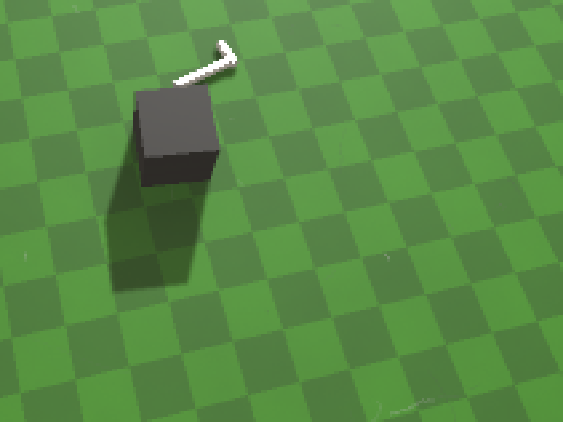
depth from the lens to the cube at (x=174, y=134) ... 26.1 centimeters.
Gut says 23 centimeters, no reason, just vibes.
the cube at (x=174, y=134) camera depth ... 26.1 centimeters.
